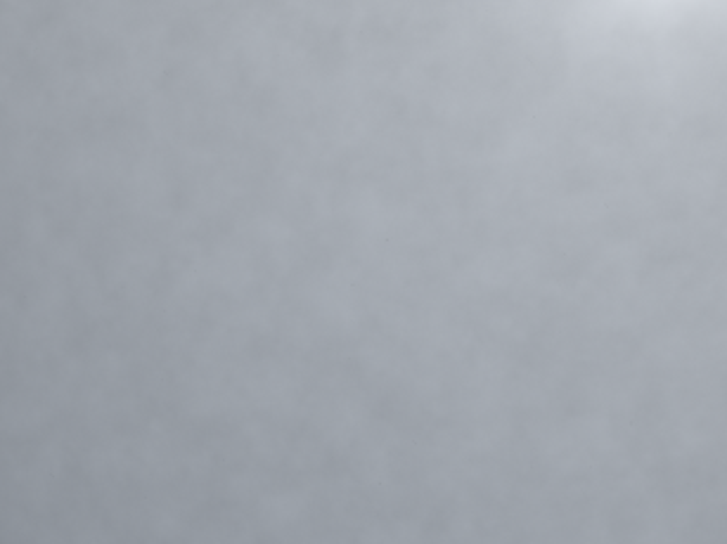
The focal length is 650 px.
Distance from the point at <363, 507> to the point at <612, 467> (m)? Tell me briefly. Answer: Roughly 0.287 m.
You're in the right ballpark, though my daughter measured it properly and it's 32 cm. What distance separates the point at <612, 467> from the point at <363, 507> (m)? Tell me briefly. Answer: Straight line: 0.32 m.
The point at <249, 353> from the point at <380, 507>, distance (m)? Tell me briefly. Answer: It comes to 0.271 m.
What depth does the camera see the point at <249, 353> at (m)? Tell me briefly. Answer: 0.868 m from the camera.
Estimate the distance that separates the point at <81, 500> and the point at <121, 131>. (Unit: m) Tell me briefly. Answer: 0.533 m
